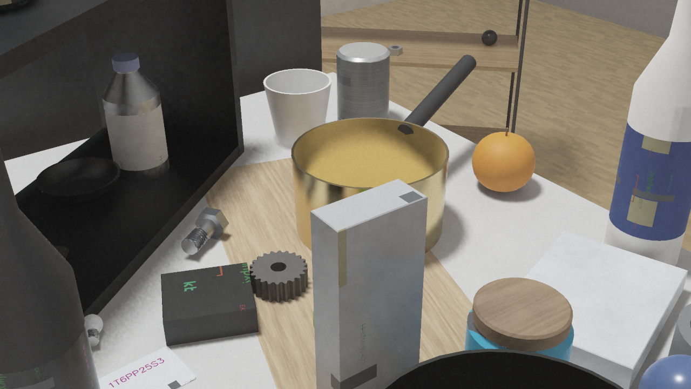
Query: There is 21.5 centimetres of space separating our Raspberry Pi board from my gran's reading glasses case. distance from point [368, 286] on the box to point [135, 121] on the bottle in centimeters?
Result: 43.9
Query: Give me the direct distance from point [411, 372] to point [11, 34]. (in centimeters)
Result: 40.4
